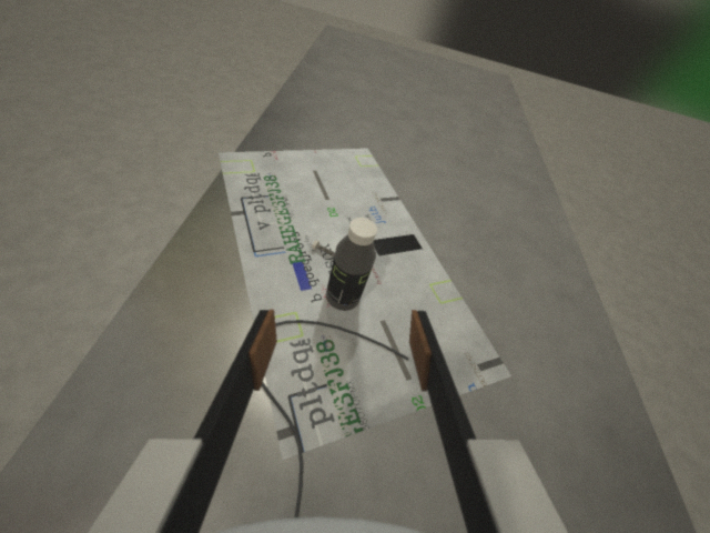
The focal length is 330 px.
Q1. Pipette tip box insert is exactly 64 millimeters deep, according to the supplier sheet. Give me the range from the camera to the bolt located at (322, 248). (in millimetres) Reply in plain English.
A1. The bolt located at (322, 248) is at a depth of 496 millimeters.

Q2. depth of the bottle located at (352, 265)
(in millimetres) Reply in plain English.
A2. The bottle located at (352, 265) sits 376 millimeters from the camera.

